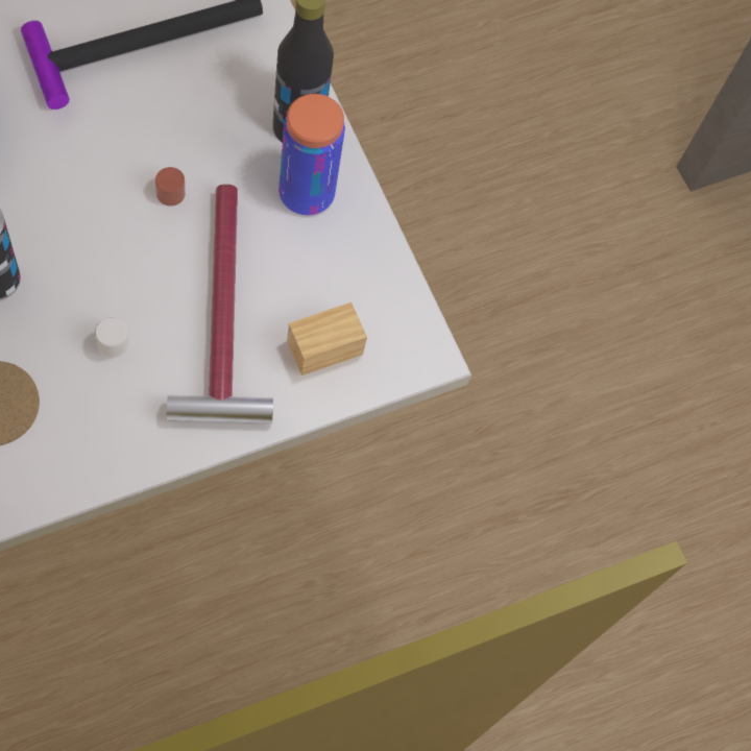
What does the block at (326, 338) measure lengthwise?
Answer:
about 0.08 meters
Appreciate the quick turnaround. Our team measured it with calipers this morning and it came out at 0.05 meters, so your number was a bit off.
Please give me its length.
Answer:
0.05 meters
